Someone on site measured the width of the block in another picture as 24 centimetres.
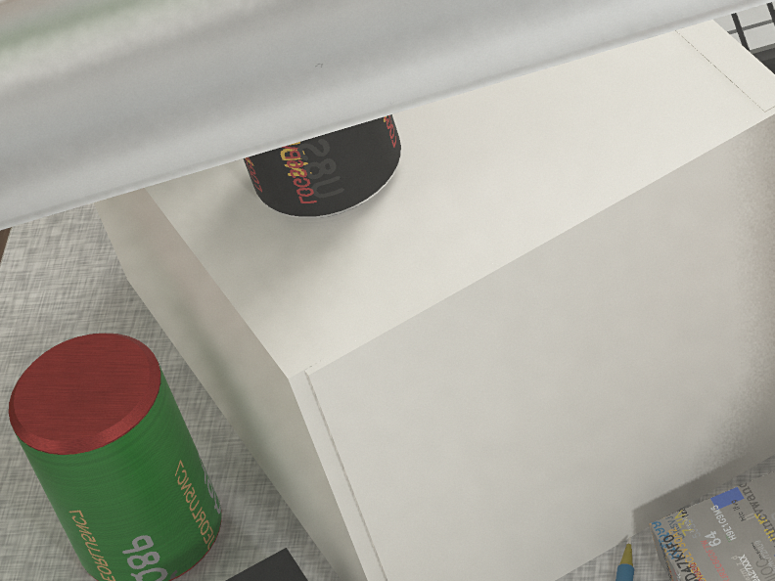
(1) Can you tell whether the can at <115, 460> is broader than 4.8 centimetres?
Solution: Yes.
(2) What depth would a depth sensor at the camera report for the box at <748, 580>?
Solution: Roughly 119.1 centimetres.
